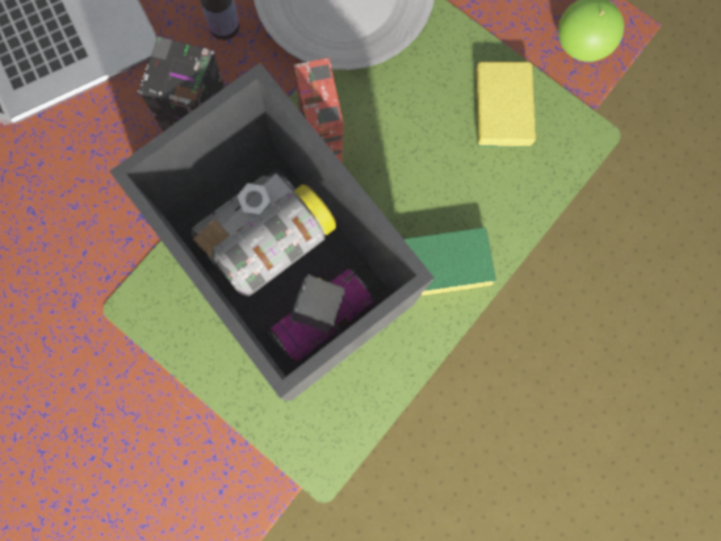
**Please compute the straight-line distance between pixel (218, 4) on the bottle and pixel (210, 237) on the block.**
0.325 metres

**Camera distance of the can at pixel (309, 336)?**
0.967 metres

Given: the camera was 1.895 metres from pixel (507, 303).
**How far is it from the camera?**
1.895 metres

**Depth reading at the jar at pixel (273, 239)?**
0.821 metres

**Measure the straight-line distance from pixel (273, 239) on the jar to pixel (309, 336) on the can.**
0.176 metres

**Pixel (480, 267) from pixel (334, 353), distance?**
0.291 metres

